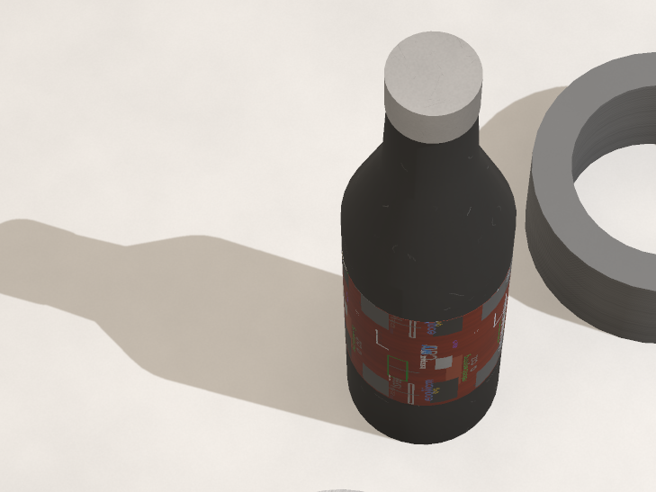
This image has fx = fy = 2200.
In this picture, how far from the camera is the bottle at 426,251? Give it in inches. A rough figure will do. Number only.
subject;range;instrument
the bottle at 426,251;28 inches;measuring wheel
28
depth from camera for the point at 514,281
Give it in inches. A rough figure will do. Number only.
34
